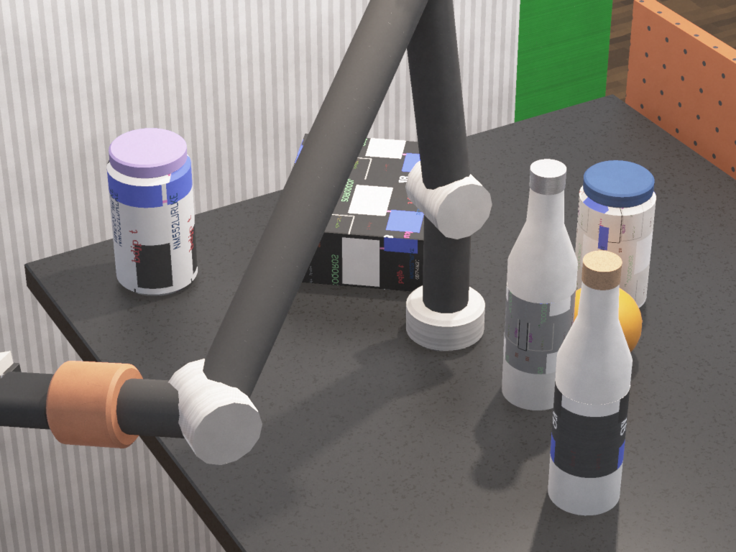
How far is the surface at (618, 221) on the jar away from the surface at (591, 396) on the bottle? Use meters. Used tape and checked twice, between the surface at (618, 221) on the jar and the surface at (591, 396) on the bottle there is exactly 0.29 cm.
I think there's been a mix-up: it looks like 0.29 m, not 0.29 cm.
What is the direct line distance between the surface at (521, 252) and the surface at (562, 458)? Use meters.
0.18 m.
